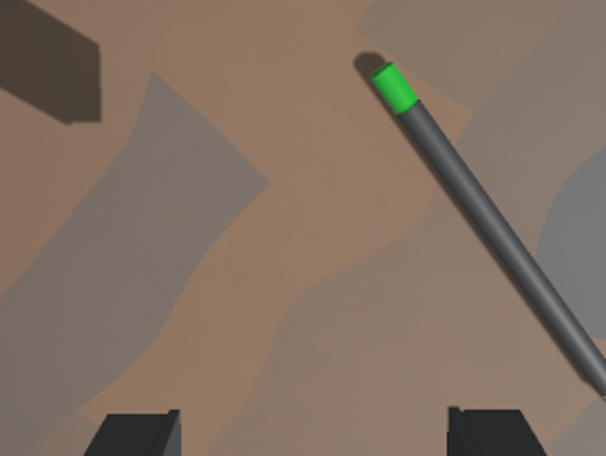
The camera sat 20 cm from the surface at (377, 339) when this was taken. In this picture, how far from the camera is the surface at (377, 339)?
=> 20 cm
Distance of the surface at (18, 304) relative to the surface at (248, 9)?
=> About 10.3 cm
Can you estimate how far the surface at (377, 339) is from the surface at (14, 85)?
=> About 12.1 cm
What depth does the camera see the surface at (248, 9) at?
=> About 17.7 cm
